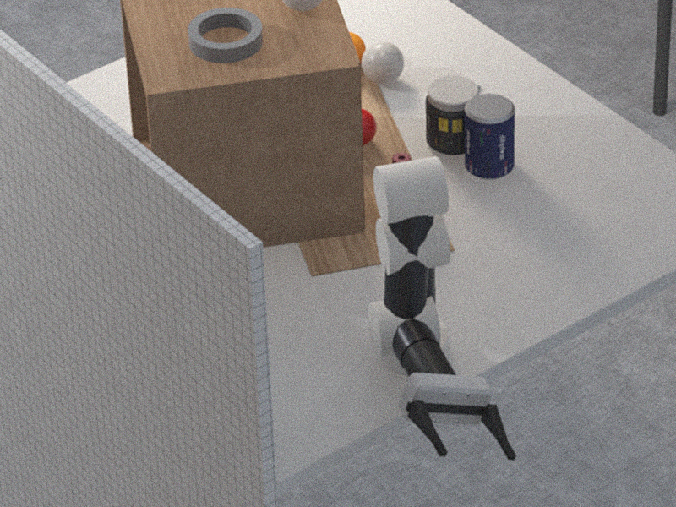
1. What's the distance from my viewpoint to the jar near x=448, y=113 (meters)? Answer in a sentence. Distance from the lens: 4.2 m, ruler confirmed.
The distance from the camera to the jar near x=448, y=113 is 4.2m.
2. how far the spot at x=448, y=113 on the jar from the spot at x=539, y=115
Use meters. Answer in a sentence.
The direct distance between the spot at x=448, y=113 on the jar and the spot at x=539, y=115 works out to 0.19m.
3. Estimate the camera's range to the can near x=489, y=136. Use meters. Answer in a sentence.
Relative to the camera, the can near x=489, y=136 sits at a depth of 4.15m.
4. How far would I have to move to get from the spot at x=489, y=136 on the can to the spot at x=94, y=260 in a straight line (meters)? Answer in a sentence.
The 3D distance between the spot at x=489, y=136 on the can and the spot at x=94, y=260 comes to 0.67m.
